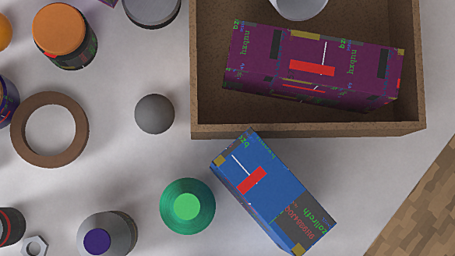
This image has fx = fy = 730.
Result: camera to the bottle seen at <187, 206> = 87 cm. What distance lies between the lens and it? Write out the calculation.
Distance from the camera = 87.0 cm (as stated)
No estimate is needed, so the answer is 87.0 cm.
